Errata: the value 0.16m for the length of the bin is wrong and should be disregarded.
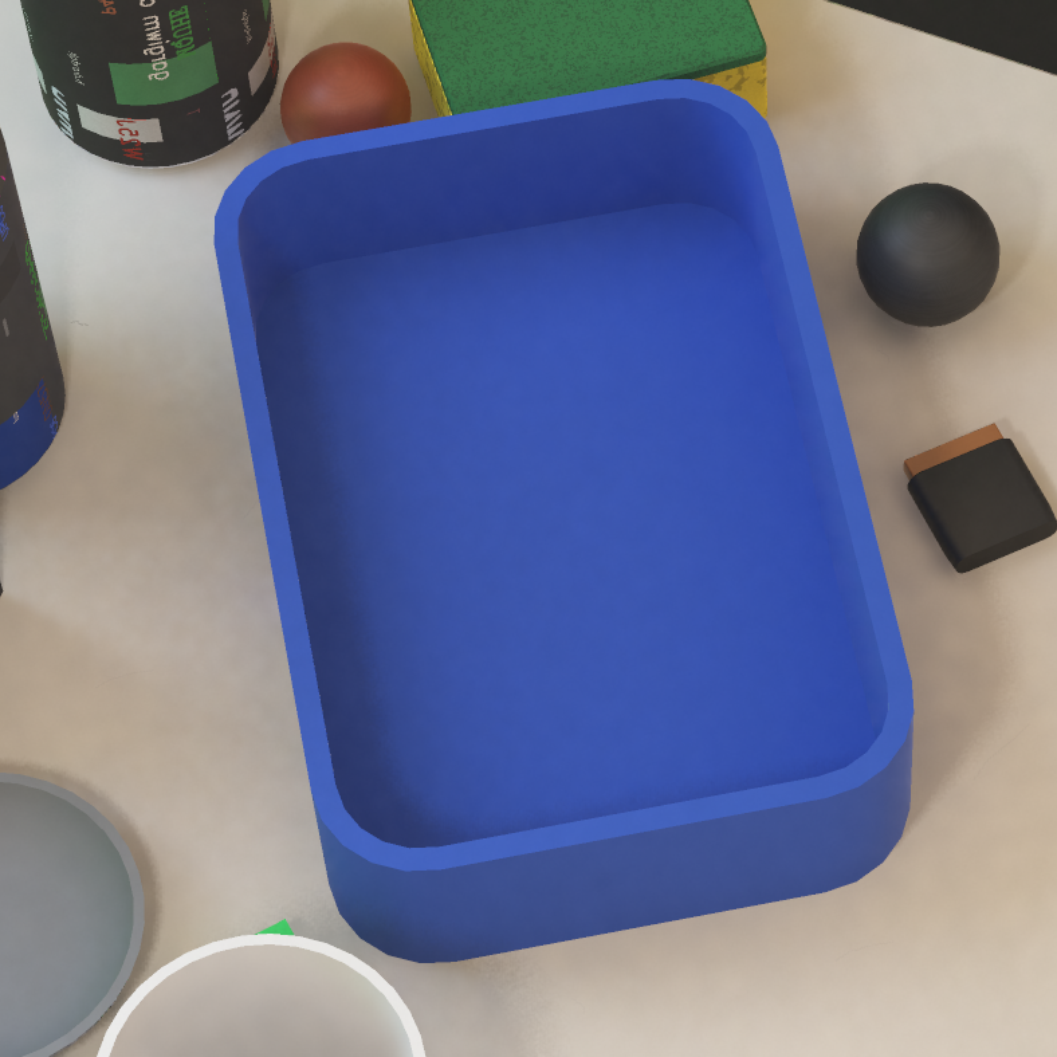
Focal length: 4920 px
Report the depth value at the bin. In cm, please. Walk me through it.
Physical span ≈ 25.0 cm
Opposite edges: (493, 109), (646, 924)
Apparent span = √((646 − 493)² + (924 − 109)²) = 829 px
Distance = focal length × physical span ÷ apparent span = 4920 × 25.0 ÷ 829 = 148.4 cm
